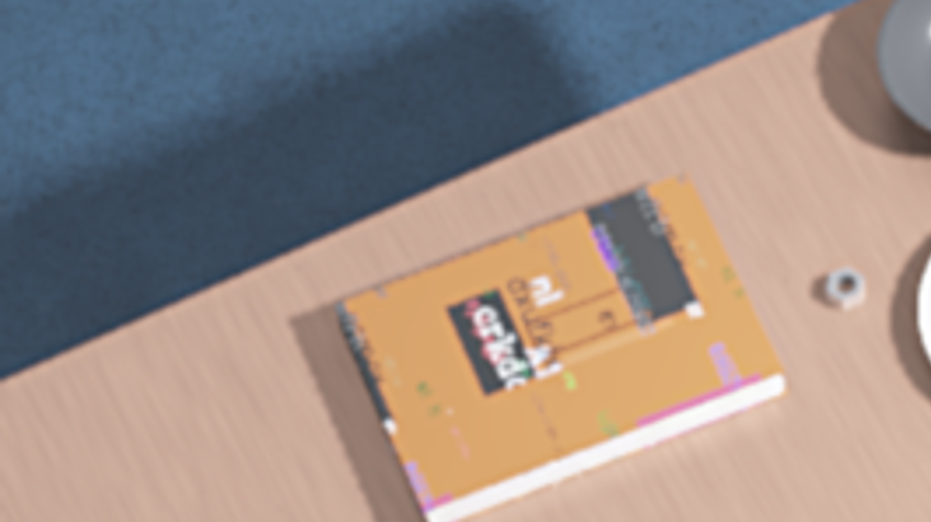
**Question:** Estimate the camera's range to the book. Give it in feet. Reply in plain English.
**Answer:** The distance from the camera to the book is 9.2 feet.

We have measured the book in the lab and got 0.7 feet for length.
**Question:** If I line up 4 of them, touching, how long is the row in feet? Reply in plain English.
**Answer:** Going by the figure you gave, it's 2.8 feet.

